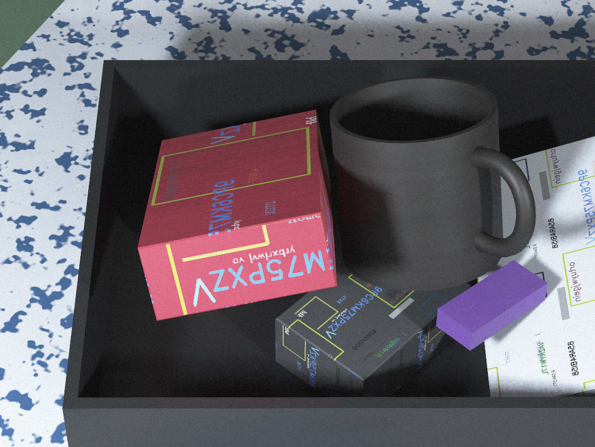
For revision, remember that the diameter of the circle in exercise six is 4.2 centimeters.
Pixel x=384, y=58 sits 108.4 centimeters from the camera.
